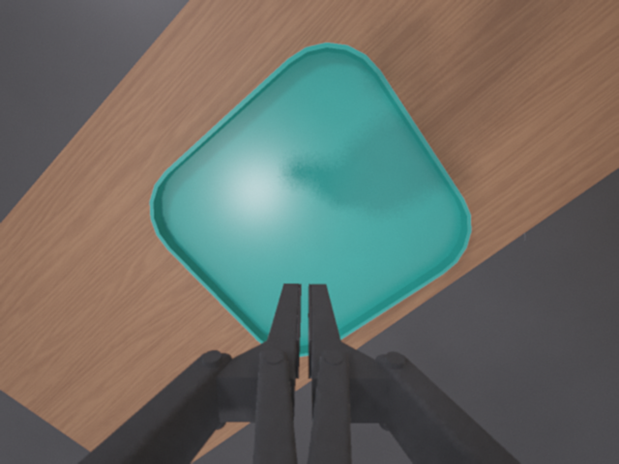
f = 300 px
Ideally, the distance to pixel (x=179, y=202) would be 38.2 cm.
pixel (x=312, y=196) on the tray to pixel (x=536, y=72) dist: 17 cm
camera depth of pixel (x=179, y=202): 22.7 cm
